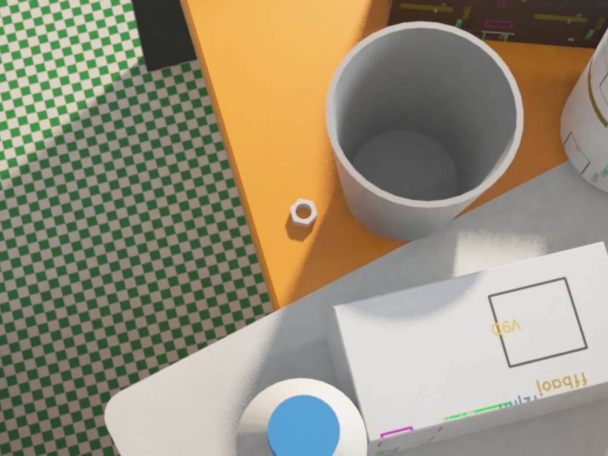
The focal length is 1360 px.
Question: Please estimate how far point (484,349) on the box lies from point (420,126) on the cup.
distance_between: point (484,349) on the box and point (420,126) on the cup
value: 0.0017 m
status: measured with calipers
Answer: That 0.0017 m doesn't fit this picture. I'd estimate 0.147 m.

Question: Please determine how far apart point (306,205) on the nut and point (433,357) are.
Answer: 0.13 m

